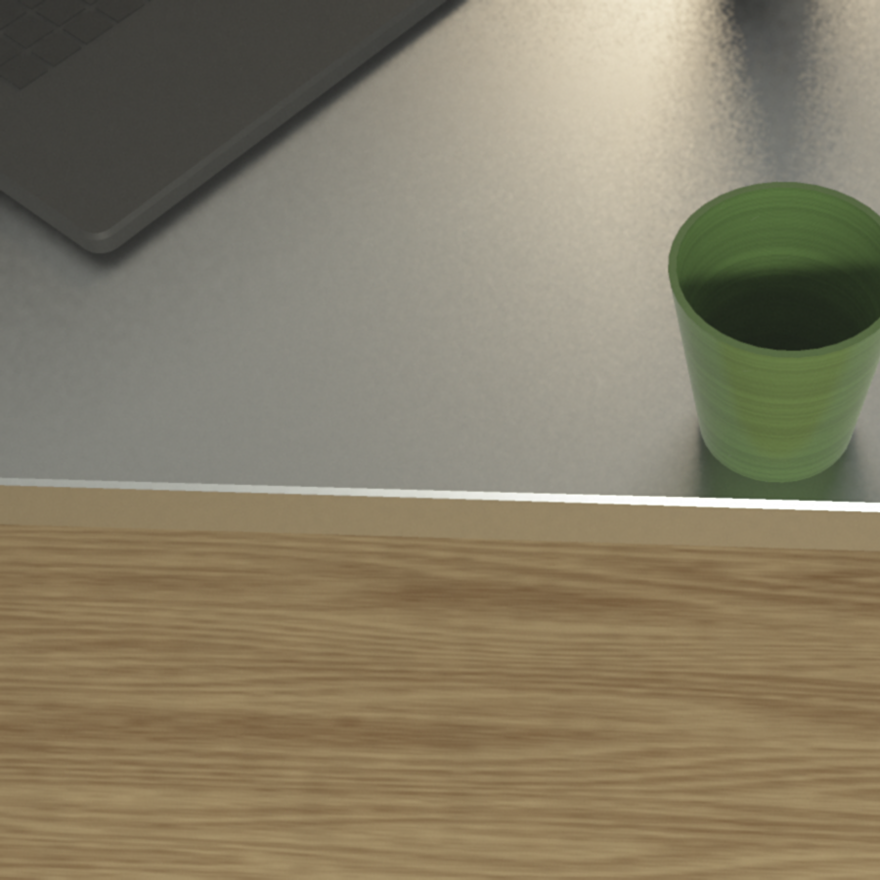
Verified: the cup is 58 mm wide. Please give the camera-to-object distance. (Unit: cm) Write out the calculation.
Real size ~ 5.8 cm (from the question)
Endpoints: (670, 288), (878, 365)
Size in the image = sqrt((878 - 670)**2 + (365 - 288)**2) = 222 px
Focal length ~ 2070 px
Distance from the camera = focal length * real size / size in the image = 2070 * 5.8 / 222 = 54.1 cm
